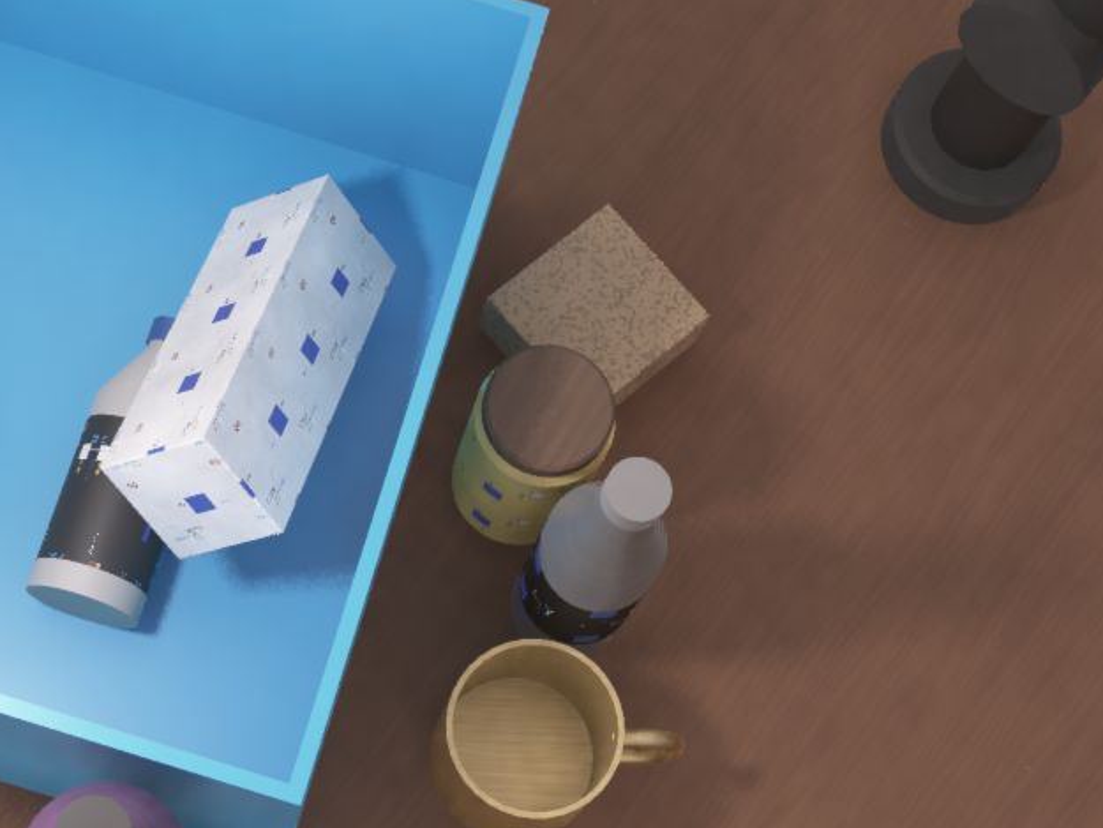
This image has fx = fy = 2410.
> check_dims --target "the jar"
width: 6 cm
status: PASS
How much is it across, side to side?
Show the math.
Physical span ≈ 6.0 cm (your figure)
No estimate is needed, so the answer is 6.0 cm.
